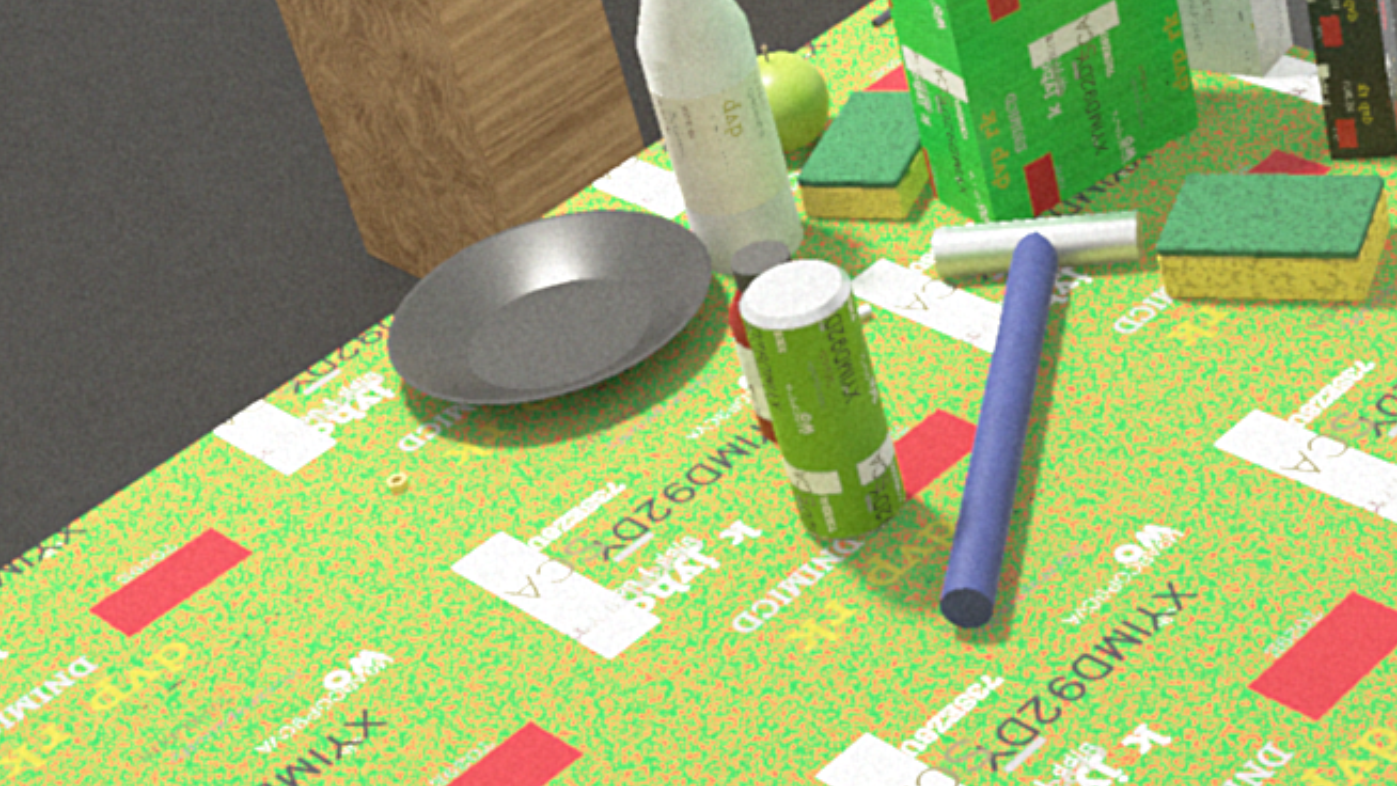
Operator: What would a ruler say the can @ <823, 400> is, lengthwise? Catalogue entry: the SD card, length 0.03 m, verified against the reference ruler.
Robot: 0.14 m
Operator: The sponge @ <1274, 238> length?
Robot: 0.12 m
